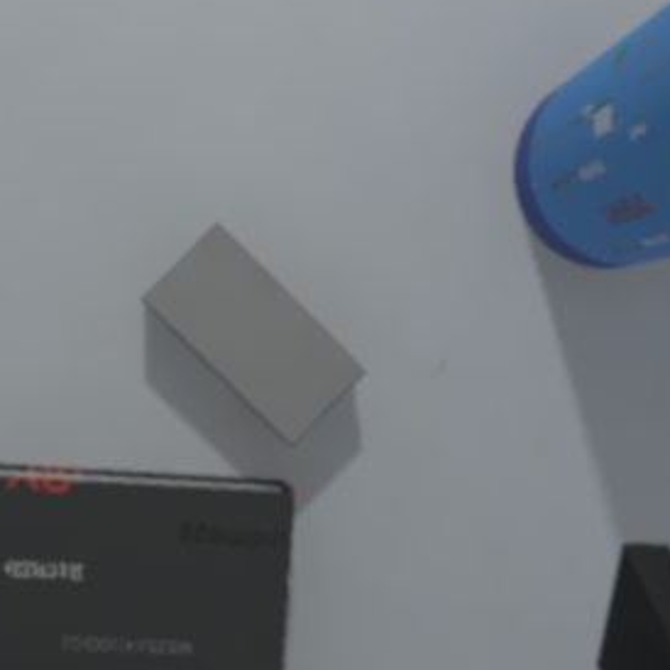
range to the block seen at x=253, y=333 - 10.9 in.
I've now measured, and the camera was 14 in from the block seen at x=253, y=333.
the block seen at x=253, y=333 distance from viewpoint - 14 in.
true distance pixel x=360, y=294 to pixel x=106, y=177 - 4.6 in.
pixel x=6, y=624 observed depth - 13.2 in.
